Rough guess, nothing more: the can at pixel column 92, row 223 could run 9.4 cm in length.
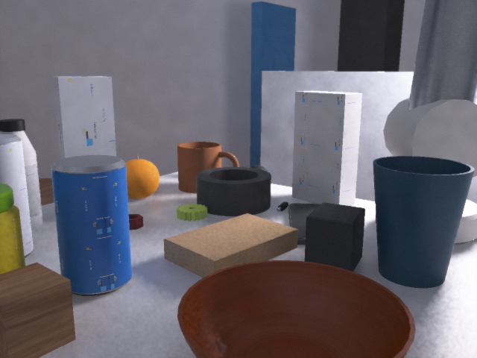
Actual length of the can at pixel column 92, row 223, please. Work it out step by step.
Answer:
Depth ~ 42.6 cm
Opposite edges: (87, 155), (98, 295)
Apparent size = sqrt((98 - 87)**2 + (295 - 155)**2) = 140 px
Focal length ~ 460 px
Real size = depth * apparent size / focal length = 42.6 * 140 / 460 = 13.0 cm
